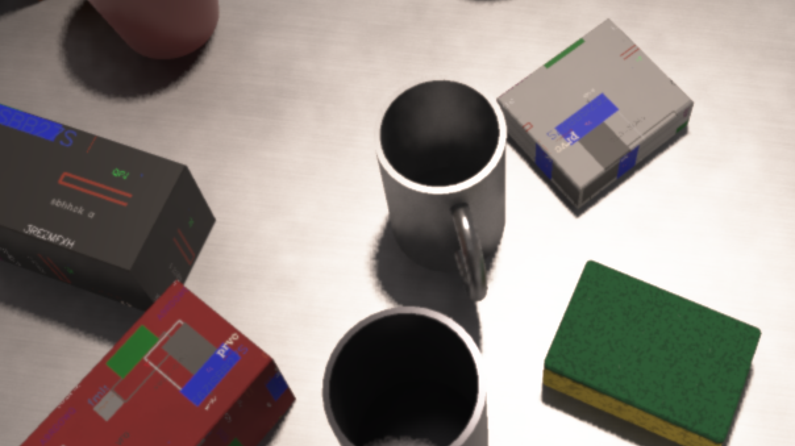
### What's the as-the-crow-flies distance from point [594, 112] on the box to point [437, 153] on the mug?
0.092m.

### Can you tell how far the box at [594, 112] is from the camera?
0.692m.

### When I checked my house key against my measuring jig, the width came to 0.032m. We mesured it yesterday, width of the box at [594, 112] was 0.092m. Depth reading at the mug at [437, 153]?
0.689m.

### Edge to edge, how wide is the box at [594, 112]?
0.092m.

